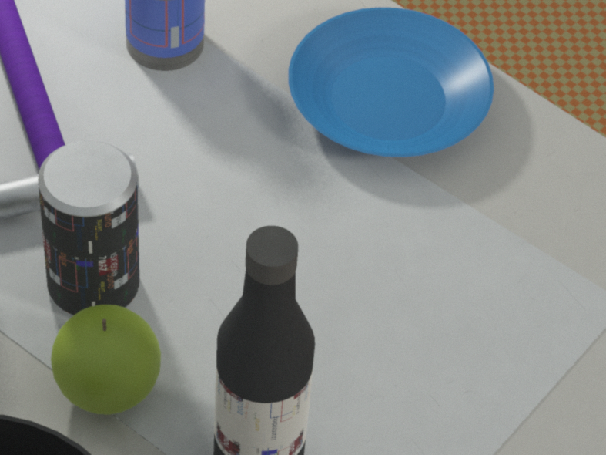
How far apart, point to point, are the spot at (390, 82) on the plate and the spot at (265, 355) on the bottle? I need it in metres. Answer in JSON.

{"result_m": 0.414}

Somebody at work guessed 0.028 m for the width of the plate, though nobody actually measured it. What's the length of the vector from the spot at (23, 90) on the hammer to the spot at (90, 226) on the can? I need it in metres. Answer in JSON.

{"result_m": 0.225}

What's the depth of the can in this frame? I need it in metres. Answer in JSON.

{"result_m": 1.221}

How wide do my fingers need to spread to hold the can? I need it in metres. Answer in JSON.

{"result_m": 0.064}

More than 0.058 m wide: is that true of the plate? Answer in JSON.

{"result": true}

